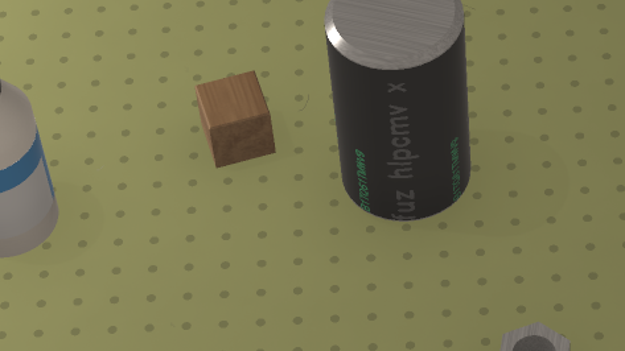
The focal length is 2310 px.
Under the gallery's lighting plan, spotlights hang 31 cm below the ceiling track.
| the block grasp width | 3 cm |
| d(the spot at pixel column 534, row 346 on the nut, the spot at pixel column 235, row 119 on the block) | 20 cm |
